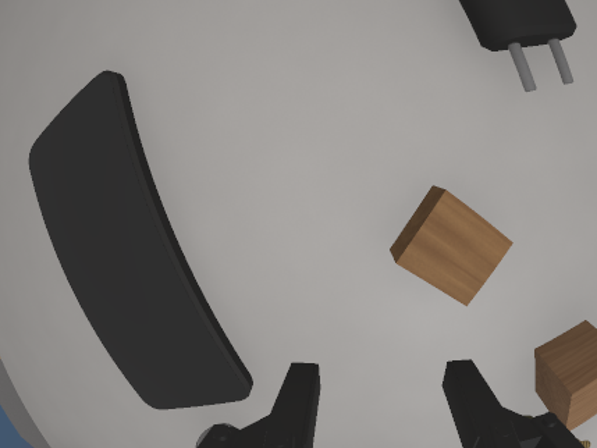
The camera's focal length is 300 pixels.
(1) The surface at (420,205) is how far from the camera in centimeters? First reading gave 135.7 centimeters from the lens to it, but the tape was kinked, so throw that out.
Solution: About 9 centimeters.
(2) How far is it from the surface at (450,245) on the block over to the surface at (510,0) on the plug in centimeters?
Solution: About 8 centimeters.
